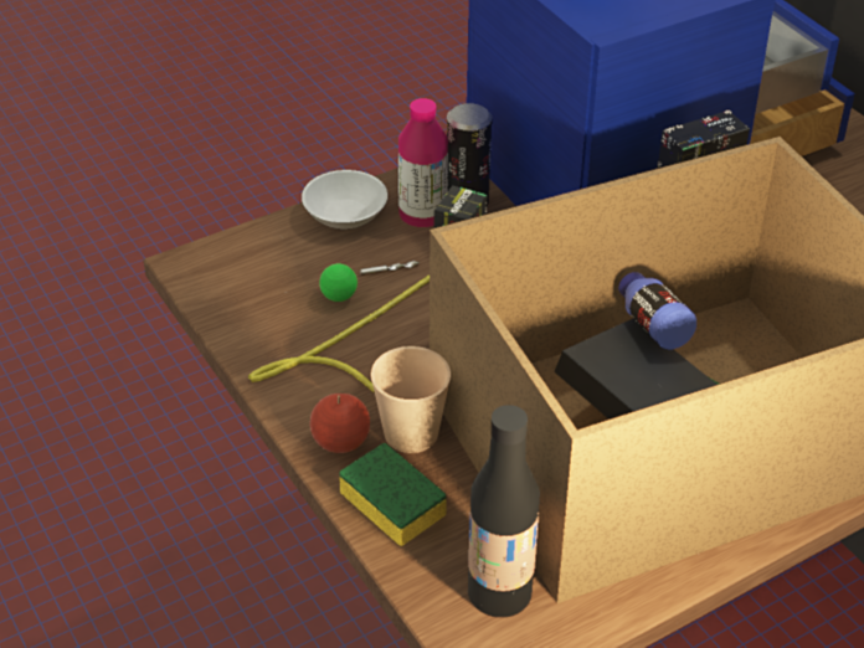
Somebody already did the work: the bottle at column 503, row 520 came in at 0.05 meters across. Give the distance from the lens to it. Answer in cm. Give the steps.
True span = 5.0 cm (given)
Edges: (471, 510), (538, 512)
Apparent span = sqrt((538 - 471)^2 + (512 - 510)^2) = 67 px
Focal length: about 1490 px
Distance = focal length * true span / apparent span = 1490 * 5.0 / 67 = 111.2 cm
